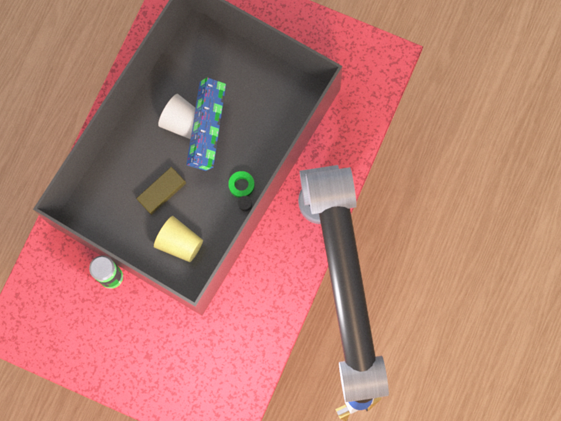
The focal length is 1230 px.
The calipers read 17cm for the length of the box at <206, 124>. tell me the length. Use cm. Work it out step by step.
True size = 17.0 cm (your figure)
Answer: 17.0 cm
